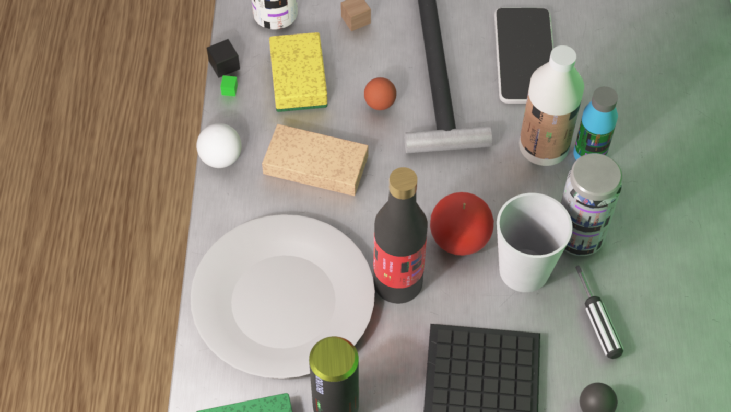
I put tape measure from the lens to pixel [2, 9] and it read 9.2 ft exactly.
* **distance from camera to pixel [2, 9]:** 9.2 ft
